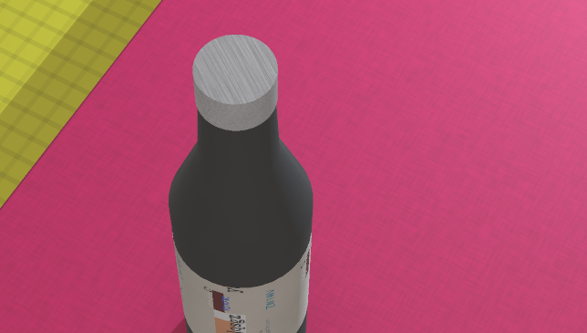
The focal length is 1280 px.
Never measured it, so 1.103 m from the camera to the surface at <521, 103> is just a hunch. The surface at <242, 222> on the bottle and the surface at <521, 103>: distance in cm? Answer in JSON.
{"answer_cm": 27.3}
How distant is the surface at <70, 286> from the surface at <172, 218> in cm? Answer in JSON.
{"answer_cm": 15.7}
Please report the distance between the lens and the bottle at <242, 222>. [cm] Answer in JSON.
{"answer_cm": 50}
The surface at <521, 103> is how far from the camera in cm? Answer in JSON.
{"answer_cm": 72.2}
